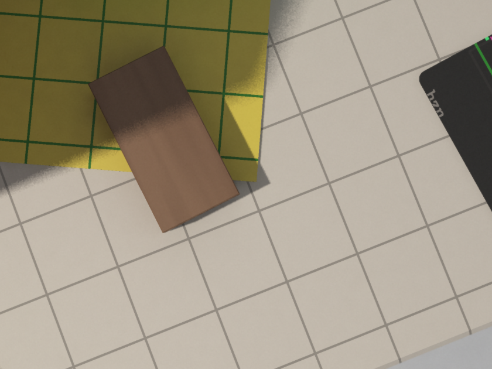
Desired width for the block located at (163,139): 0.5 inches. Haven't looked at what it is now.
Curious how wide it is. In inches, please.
1.1

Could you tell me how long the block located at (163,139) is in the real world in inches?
2.2

